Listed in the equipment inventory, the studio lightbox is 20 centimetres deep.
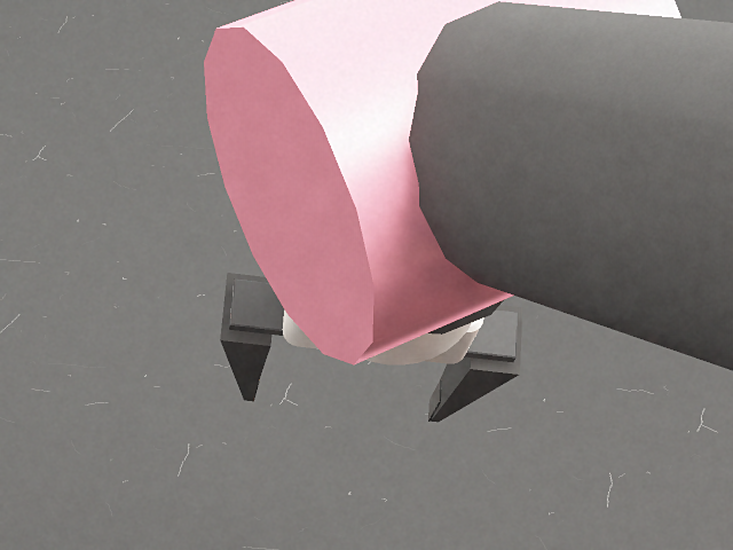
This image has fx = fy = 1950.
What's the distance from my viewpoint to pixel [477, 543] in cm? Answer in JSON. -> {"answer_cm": 95.3}
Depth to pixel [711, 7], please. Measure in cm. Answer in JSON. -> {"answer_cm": 134.5}
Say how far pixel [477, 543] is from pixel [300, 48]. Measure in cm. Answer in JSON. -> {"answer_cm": 45.4}
